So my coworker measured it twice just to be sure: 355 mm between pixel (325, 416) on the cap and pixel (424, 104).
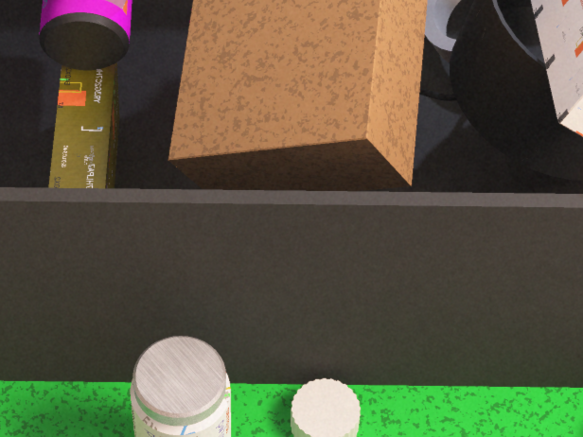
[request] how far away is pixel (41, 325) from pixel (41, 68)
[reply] From pixel (41, 68) to pixel (41, 325) it is 347 mm.
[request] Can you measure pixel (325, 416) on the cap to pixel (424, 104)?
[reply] Going straight from pixel (325, 416) on the cap to pixel (424, 104) covers 355 mm.
